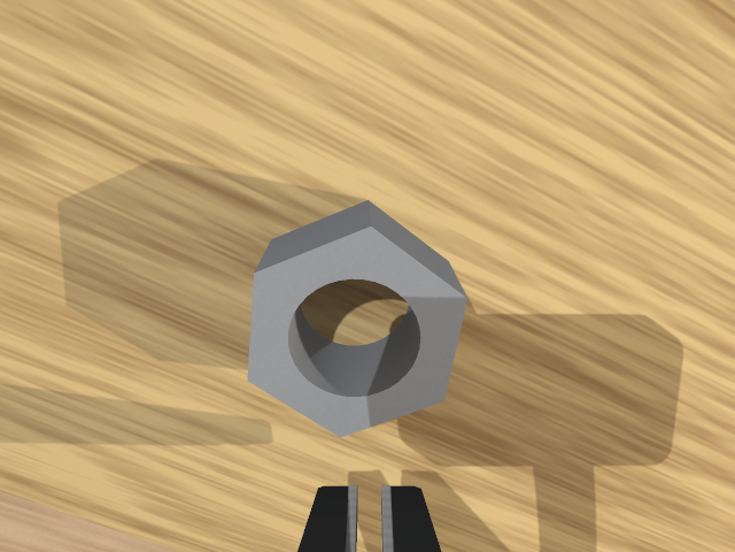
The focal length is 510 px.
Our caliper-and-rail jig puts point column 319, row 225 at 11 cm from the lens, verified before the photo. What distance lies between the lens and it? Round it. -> 11 cm
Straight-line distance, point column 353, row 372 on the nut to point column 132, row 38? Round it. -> 8 cm
